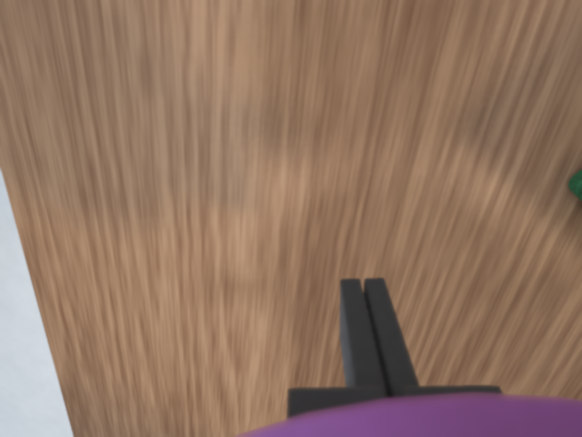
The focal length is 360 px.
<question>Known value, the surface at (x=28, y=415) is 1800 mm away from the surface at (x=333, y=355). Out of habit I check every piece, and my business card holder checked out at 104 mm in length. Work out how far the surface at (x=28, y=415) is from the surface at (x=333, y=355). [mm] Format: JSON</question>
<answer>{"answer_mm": 1800}</answer>
